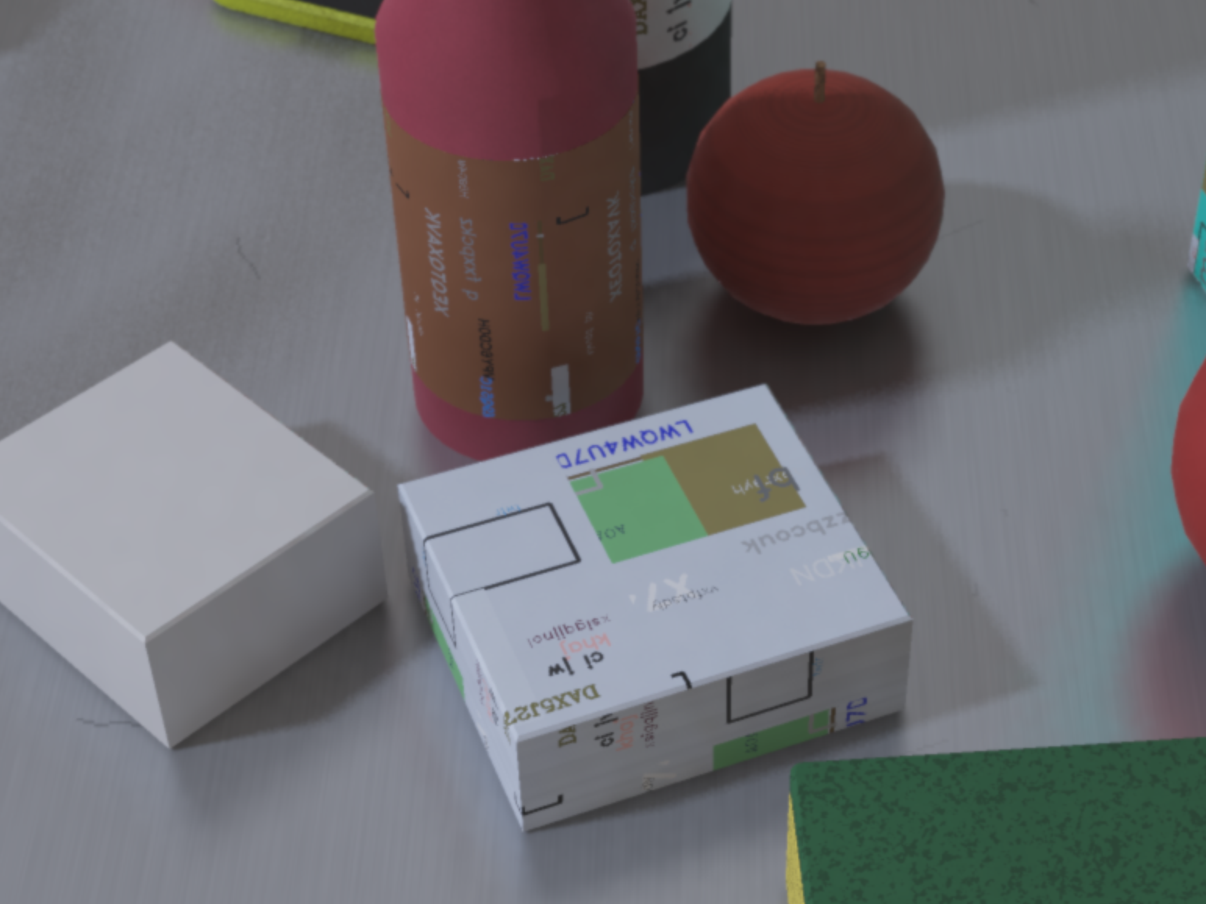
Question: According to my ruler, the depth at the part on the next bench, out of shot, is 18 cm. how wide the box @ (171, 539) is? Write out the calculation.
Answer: Distance from the camera ≈ 53.8 cm
Edge pixels: (32, 628), (304, 440)
Apparent size = √((304 - 32)² + (628 - 440)²) = 331 px
Focal length ≈ 2540 px
True size = distance from the camera × apparent size / focal length = 53.8 × 331 / 2540 = 7.0 cm
